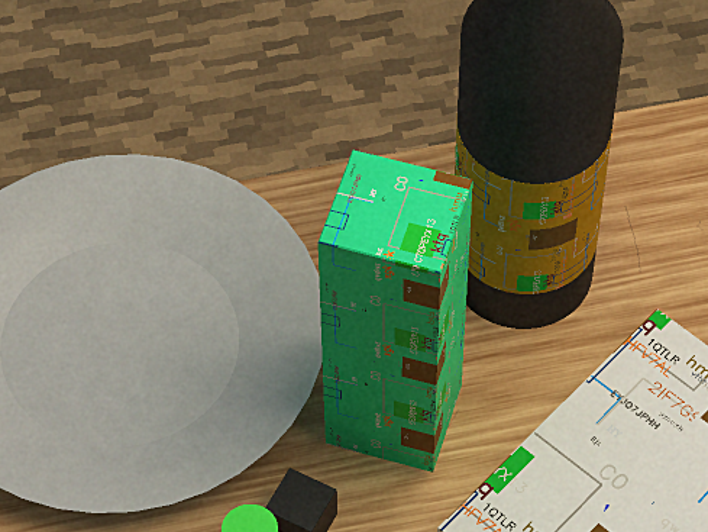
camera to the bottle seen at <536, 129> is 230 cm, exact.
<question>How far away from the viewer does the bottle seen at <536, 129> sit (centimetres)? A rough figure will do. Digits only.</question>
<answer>230</answer>
